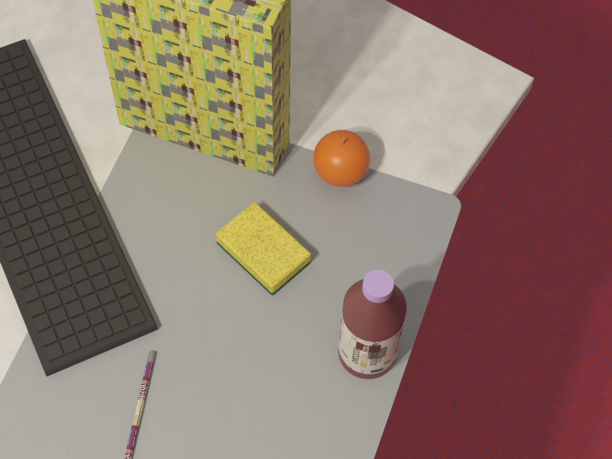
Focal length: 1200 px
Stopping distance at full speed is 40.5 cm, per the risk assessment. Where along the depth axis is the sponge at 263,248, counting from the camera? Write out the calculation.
Actual span ~ 9.8 cm
Edge pixels: (232, 219), (294, 277)
Apparent span = sqrt((294 - 232)**2 + (277 - 219)**2) = 85 px
Depth = focal length * actual span / apparent span = 1200 * 9.8 / 85 = 138.4 cm
